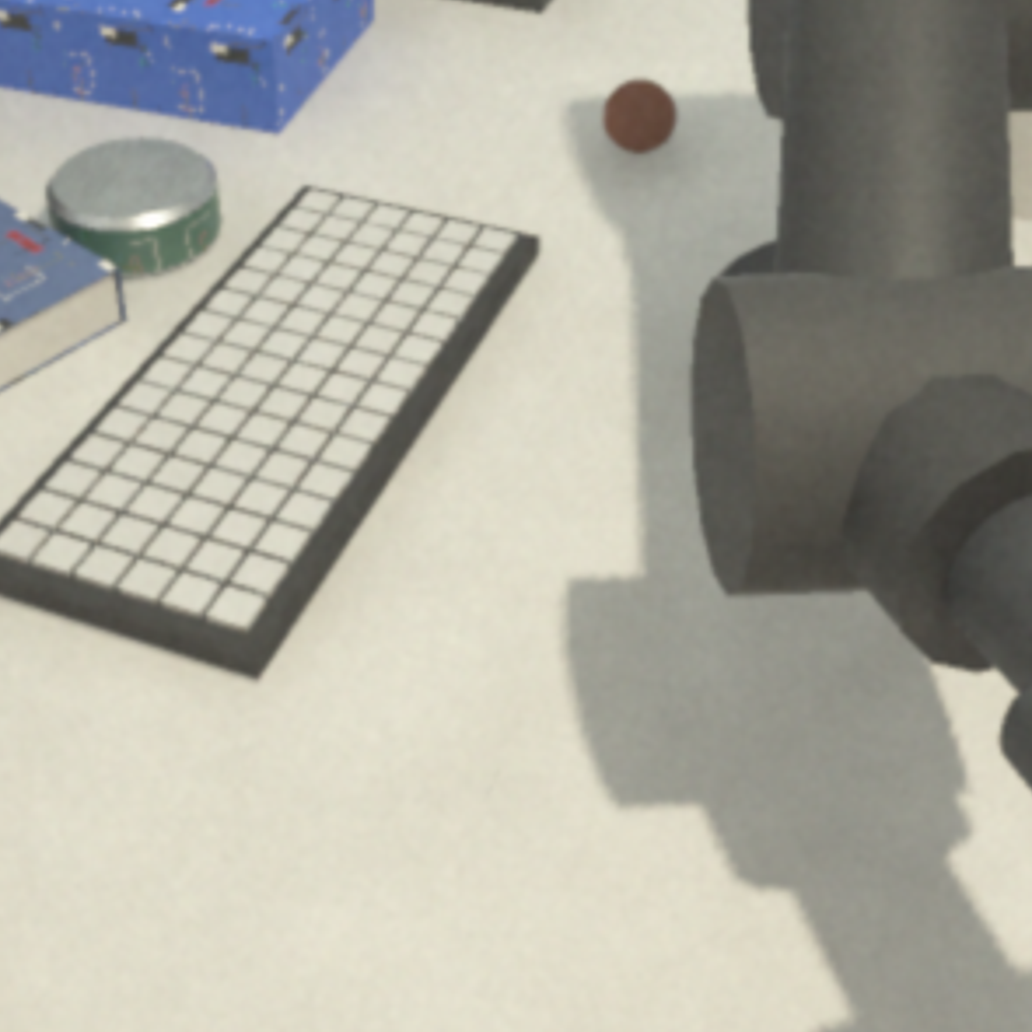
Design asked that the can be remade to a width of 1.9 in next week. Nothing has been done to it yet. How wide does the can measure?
3.2 in

